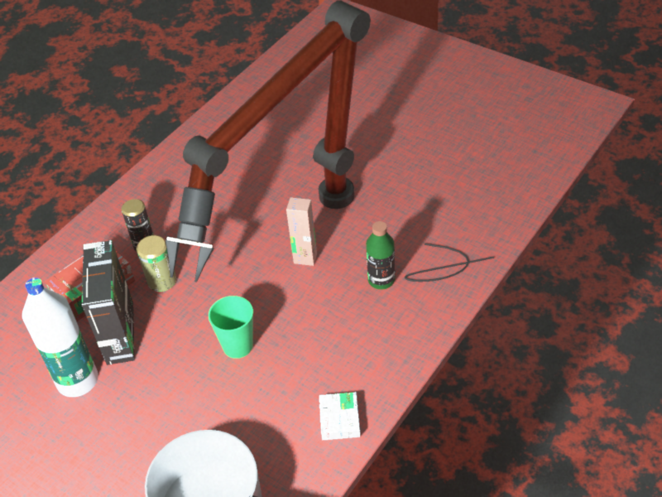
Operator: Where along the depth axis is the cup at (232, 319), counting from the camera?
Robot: Approx. 2.01 meters.
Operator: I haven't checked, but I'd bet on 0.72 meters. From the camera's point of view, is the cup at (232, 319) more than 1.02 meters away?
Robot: Yes.
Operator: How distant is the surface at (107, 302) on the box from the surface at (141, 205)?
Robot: Approx. 0.34 meters.
